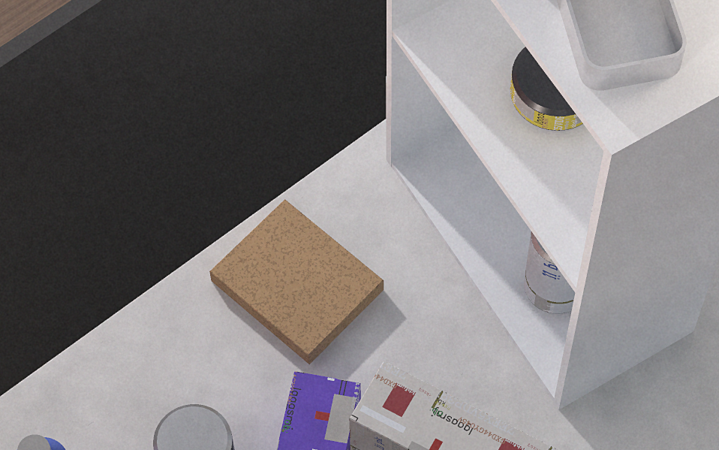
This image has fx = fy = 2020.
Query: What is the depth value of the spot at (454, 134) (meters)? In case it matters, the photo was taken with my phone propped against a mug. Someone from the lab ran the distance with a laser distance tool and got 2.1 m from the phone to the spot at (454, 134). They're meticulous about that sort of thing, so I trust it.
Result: 2.1
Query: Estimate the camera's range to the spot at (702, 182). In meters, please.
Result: 1.66
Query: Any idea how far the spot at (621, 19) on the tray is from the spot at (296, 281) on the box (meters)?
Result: 0.57
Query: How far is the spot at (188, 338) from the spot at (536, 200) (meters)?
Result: 0.42
